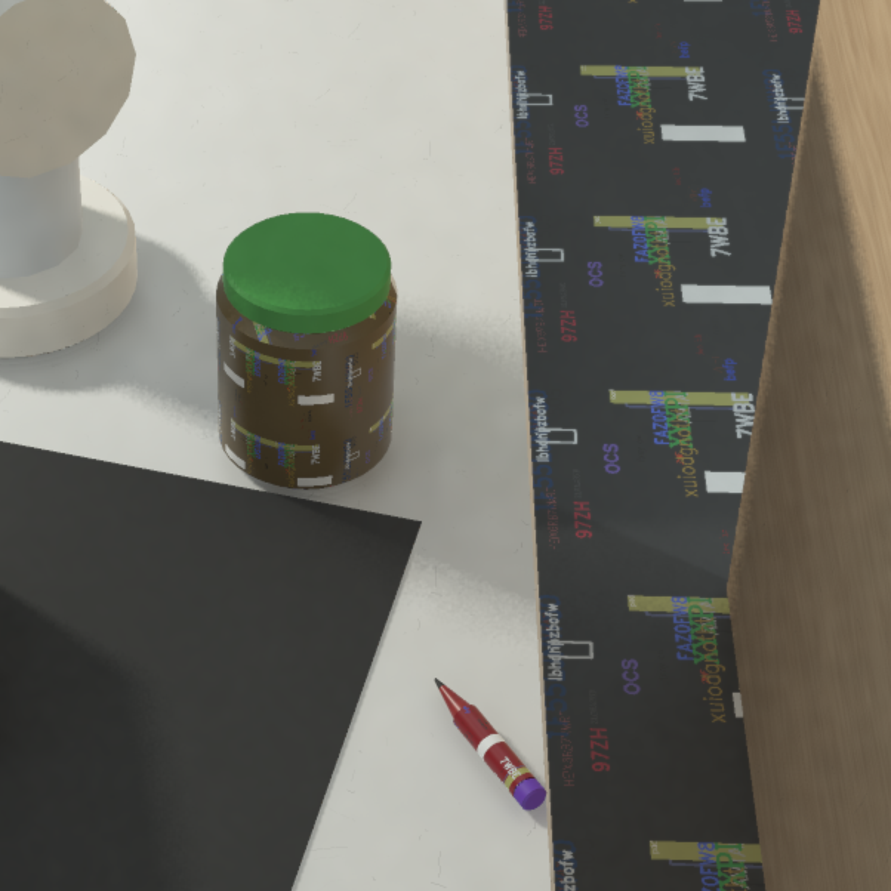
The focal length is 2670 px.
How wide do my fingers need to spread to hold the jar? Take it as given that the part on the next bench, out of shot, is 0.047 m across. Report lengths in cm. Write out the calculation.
Distance from the camera ≈ 132.0 cm
Endpoints: (218, 350), (394, 350)
Size in the image = 394 - 218 = 176 px
True size = distance from the camera * size in the image / focal length = 132.0 * 176 / 2670 = 8.7 cm
